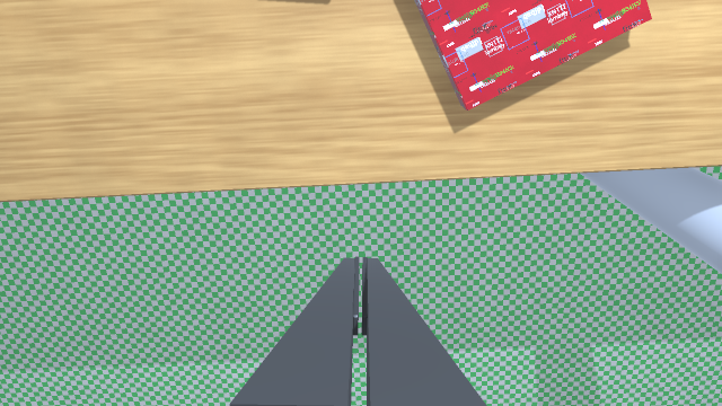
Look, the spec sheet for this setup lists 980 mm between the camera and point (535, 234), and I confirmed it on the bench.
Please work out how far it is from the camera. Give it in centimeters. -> 98cm
